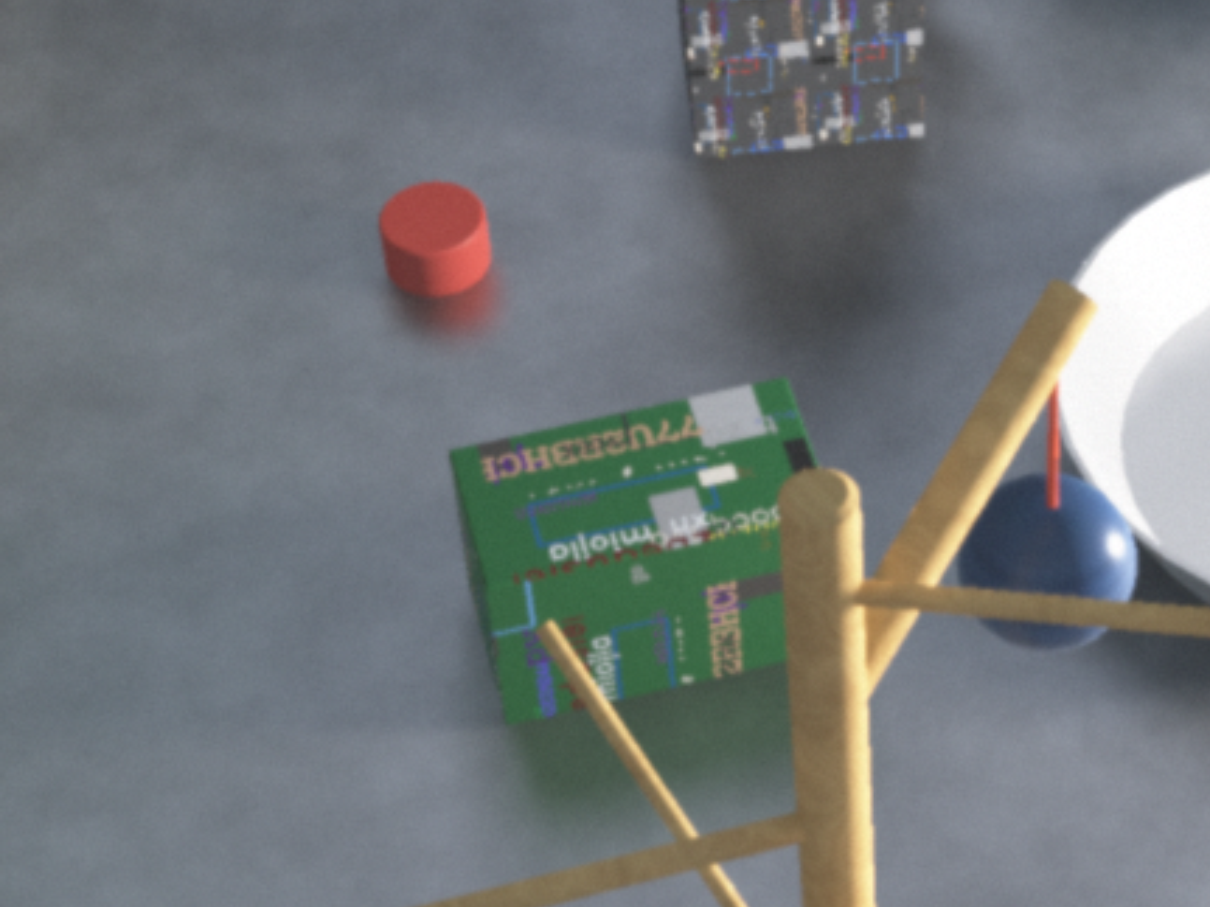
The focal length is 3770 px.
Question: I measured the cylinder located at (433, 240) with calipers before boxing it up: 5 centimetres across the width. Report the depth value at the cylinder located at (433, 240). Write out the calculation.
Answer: True span ≈ 5.0 cm (given)
Edges: (382, 247), (487, 229)
Apparent span = √((487 - 382)² + (247 - 229)²) = 107 px
Distance = focal length · true span / apparent span = 3770 · 5.0 / 107 = 176.2 cm
